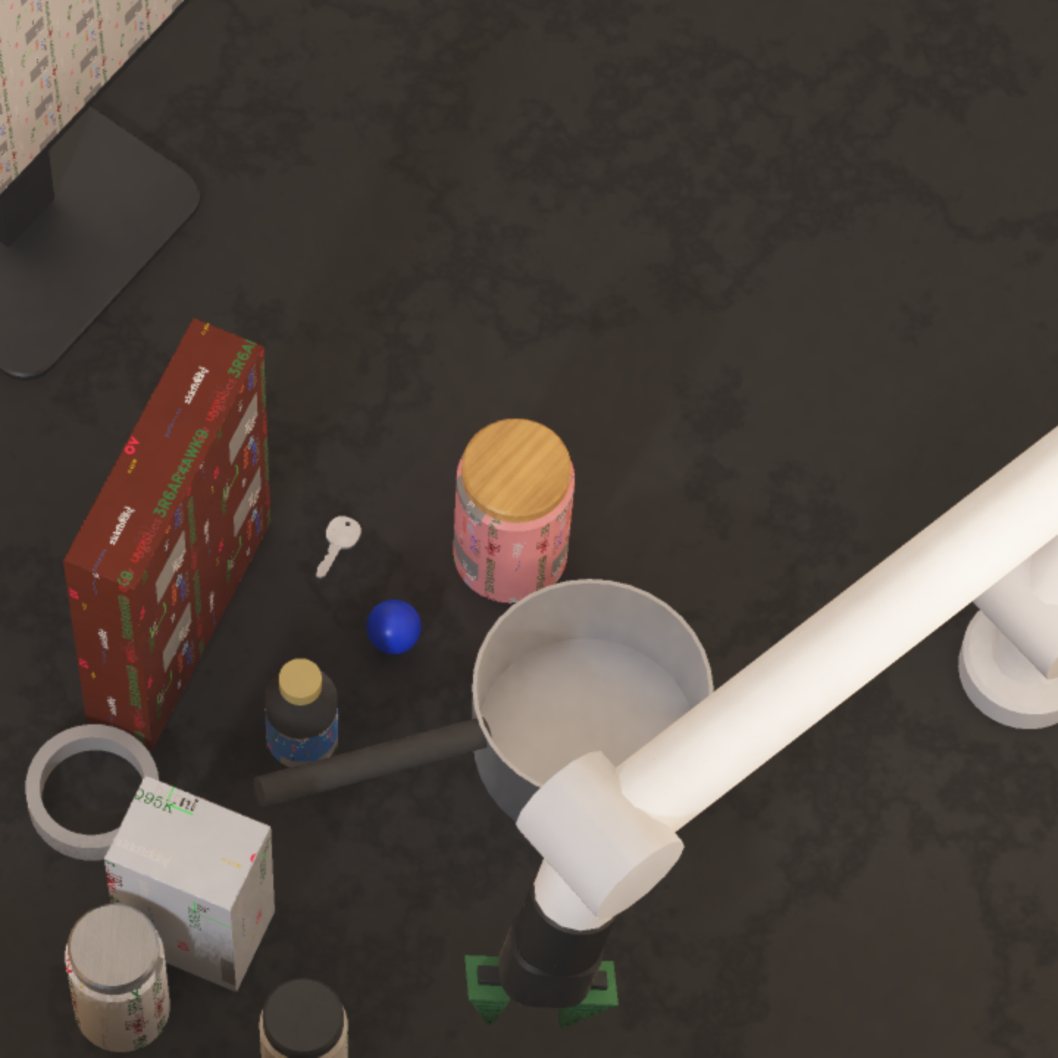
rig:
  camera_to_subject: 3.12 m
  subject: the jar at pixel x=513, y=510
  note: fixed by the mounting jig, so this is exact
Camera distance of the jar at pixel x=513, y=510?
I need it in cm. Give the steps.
Depth ≈ 312.0 cm (from the question)
No estimate is needed, so the answer is 312.0 cm.
